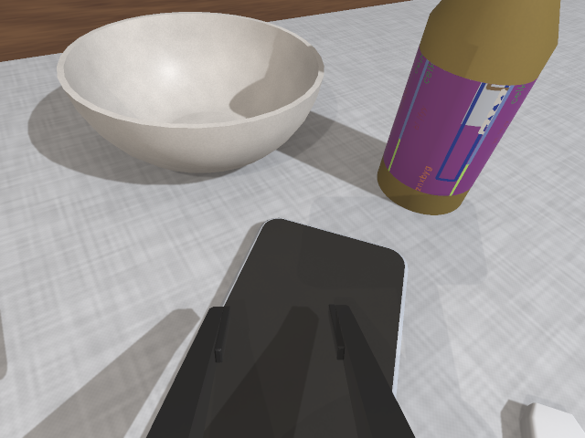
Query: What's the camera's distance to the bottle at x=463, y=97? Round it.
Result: 15 centimeters.
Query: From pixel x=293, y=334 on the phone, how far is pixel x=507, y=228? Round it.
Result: 14 centimeters.
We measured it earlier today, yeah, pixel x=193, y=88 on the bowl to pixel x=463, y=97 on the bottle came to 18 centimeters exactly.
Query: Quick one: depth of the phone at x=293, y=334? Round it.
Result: 14 centimeters.
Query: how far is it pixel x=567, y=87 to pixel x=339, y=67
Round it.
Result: 21 centimeters.
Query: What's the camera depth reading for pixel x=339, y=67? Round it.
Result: 32 centimeters.
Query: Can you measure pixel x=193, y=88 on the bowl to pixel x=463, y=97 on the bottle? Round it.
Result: 18 centimeters.
